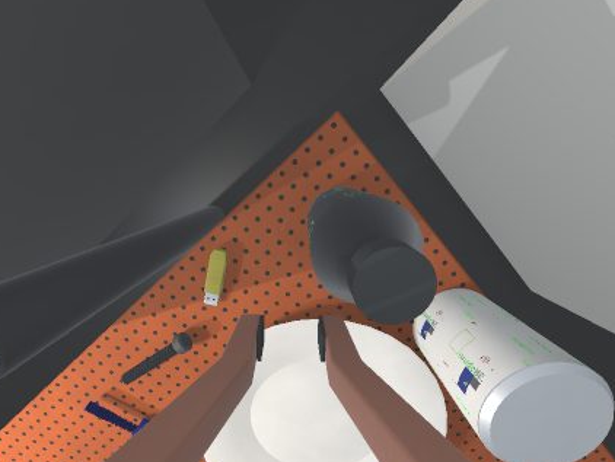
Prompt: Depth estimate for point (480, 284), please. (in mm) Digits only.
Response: 1115

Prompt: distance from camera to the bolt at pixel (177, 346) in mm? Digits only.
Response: 248

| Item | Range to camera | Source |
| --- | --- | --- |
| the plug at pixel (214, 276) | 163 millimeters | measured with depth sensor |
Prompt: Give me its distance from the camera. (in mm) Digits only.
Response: 163

